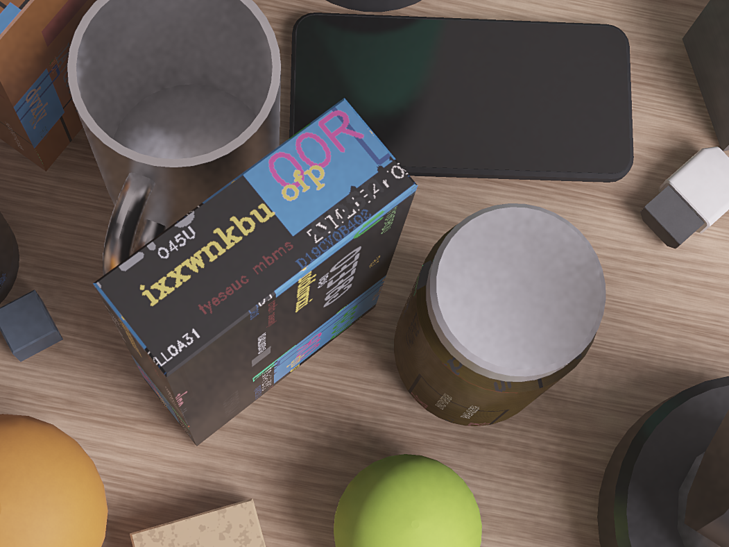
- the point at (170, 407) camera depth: 51.2 centimetres.
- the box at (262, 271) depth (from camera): 39.6 centimetres.
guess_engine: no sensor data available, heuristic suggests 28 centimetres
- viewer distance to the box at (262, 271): 39.6 centimetres.
